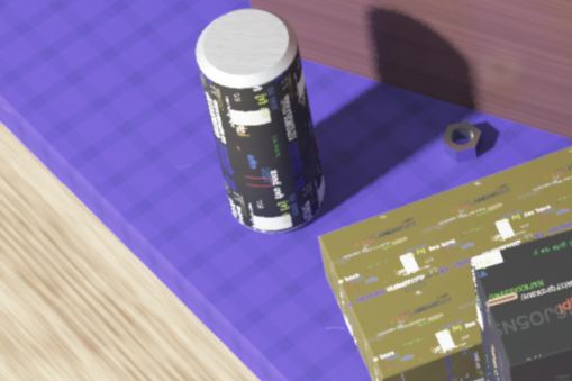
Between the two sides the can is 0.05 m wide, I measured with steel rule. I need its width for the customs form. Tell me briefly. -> That's given as 0.05 m.
